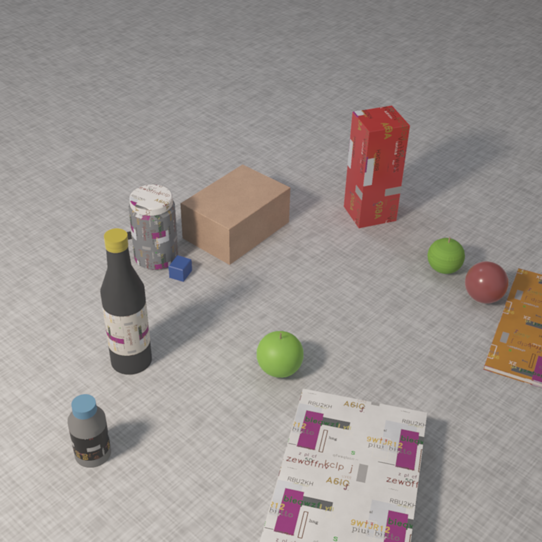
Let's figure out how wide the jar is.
7.1cm
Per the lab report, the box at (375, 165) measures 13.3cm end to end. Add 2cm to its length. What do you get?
15.3cm
